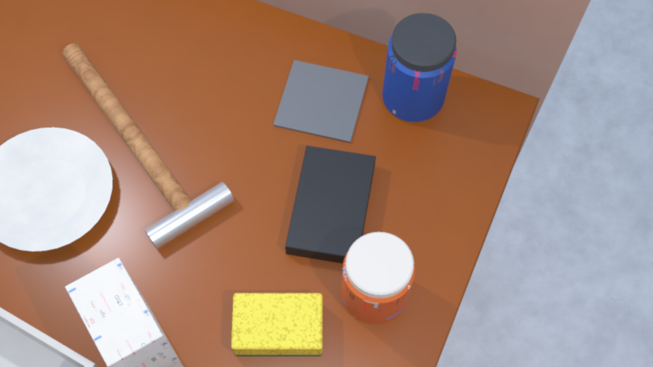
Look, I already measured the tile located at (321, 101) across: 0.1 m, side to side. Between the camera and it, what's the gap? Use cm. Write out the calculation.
Real size = 10.0 cm (as stated)
Opposite edges: (284, 92), (359, 109)
Size in pixels = √((359 - 284)² + (109 - 92)²) = 77 px
Focal length ≈ 800 px
Distance from the camera = focal length · real size / size in pixels = 800 · 10.0 / 77 = 103.9 cm
